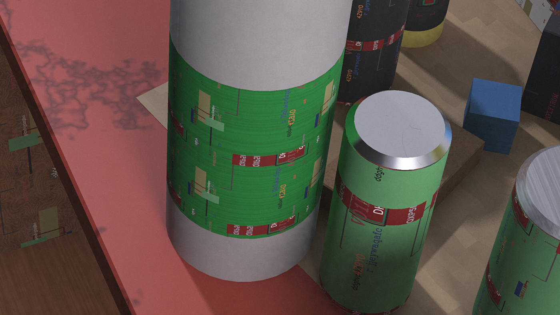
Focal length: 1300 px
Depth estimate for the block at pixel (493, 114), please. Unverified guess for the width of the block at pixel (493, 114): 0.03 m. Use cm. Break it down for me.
Real span ≈ 3.5 cm
Edges: (464, 111), (519, 121)
Apparent span = √((519 - 464)² + (121 - 111)²) = 56 px
Distance from the camera = focal length × real span / apparent span = 1300 × 3.5 / 56 = 81.2 cm
